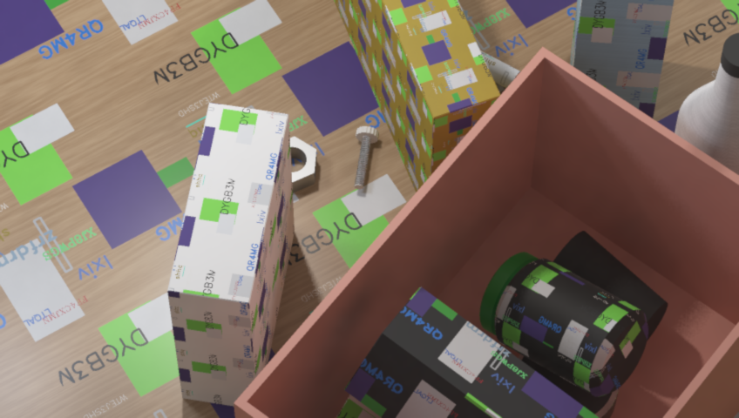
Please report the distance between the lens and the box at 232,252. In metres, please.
Approx. 2.22 m.
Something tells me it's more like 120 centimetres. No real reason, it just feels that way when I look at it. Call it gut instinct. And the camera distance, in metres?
Approx. 2.22 m.
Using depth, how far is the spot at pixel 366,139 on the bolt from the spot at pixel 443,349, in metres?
Approx. 0.33 m.
